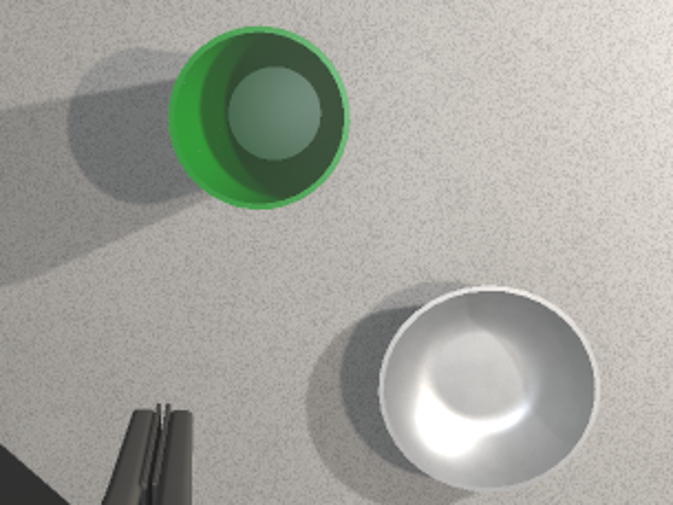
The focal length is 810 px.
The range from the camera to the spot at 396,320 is 521 mm.
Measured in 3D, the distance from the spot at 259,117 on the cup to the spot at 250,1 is 71 mm.
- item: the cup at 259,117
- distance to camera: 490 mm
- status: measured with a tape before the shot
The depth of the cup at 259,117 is 490 mm.
